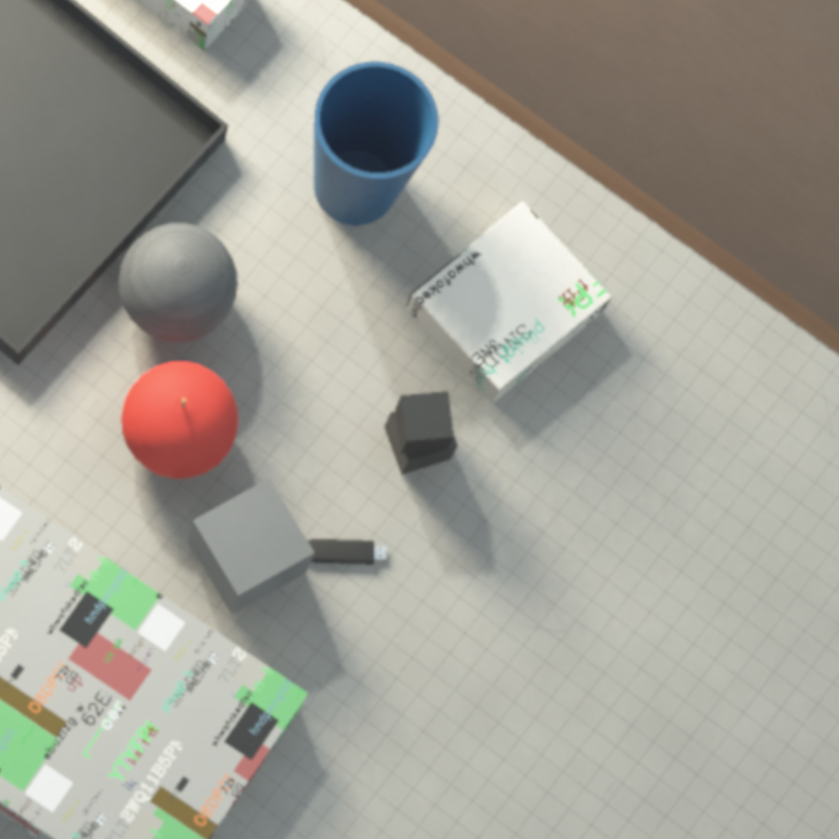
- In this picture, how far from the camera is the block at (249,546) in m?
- About 1.81 meters
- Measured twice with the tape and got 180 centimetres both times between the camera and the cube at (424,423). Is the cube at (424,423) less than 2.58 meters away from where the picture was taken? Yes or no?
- Yes
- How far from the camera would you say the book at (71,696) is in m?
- About 1.79 meters
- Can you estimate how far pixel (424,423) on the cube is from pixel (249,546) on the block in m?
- About 0.12 meters
